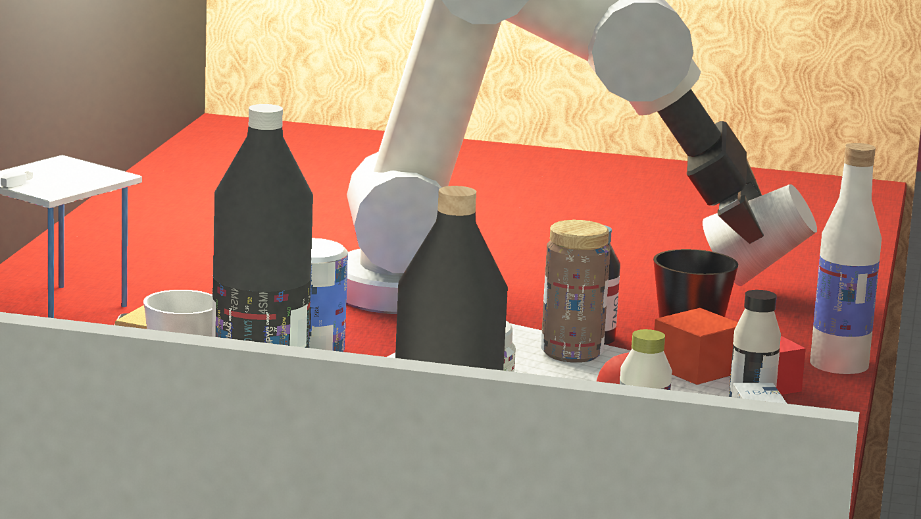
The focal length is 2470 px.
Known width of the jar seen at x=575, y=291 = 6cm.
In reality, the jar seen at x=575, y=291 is 6cm wide.
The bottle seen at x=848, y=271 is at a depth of 237cm.
